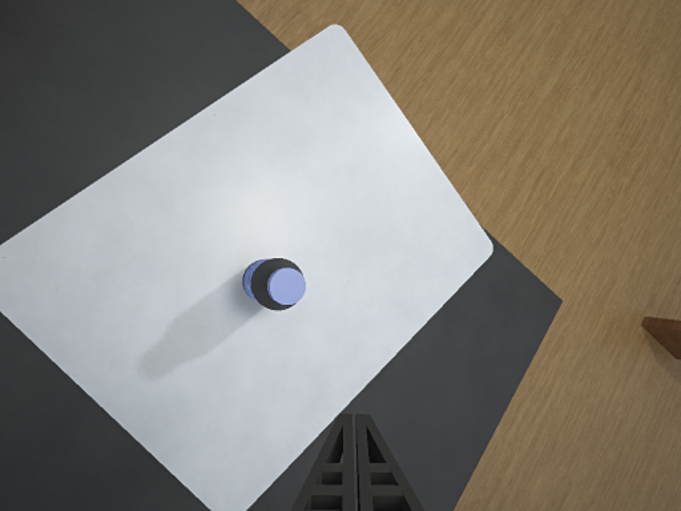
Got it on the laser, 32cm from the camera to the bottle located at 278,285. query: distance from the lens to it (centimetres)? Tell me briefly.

The depth is 32cm.

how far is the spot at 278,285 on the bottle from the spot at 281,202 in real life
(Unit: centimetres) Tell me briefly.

I get 16cm.

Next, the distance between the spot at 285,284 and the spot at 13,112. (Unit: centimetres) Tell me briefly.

31.2cm

